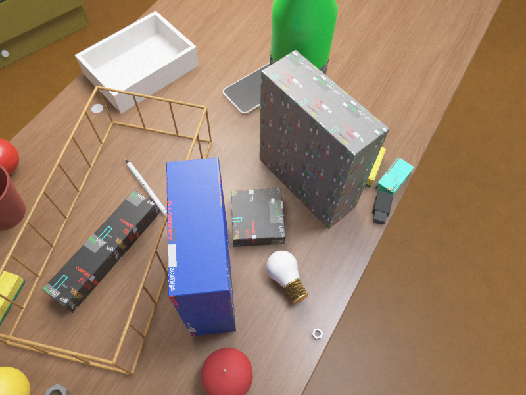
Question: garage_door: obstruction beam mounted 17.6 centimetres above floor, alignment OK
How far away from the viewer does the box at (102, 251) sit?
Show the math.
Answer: True size ≈ 18.8 cm
Edge pixels: (57, 301), (147, 198)
Size in pixels = √((147 - 57)² + (301 - 198)²) = 137 px
Focal length ≈ 450 px
Depth = focal length · true size / size in pixels = 450 · 18.8 / 137 = 61.8 cm
